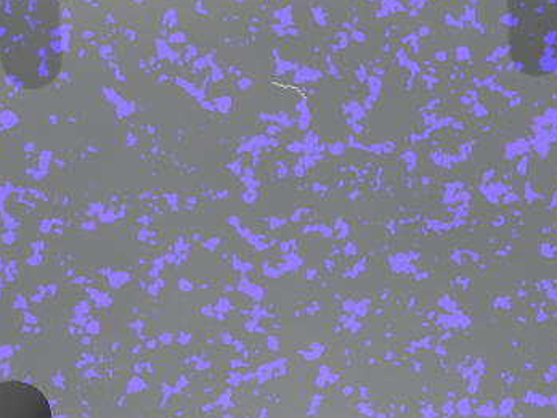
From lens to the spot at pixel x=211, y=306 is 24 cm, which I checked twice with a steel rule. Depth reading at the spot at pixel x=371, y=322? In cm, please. 23.9 cm from the camera.
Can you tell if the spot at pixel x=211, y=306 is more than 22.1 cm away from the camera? Yes.
